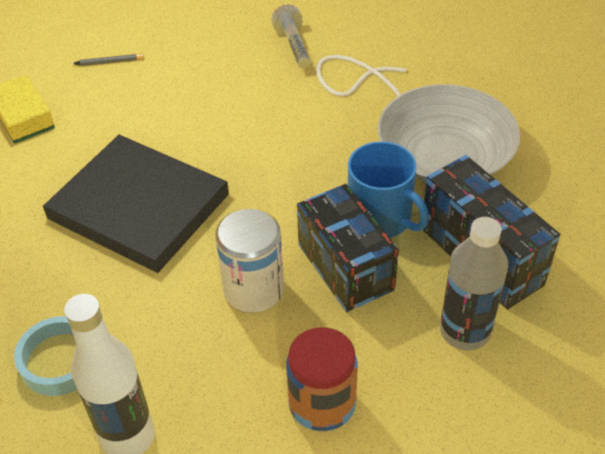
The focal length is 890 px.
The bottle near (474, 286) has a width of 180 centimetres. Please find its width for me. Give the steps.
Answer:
180 centimetres can't be right, so I'll go by the picture.
Depth ≈ 95.3 cm
Endpoints: (447, 278), (502, 289)
Size in the image = √((502 - 447)² + (289 - 278)²) = 56 px
Physical size = depth · size in the image / focal length = 95.3 · 56 / 890 = 6.0 cm
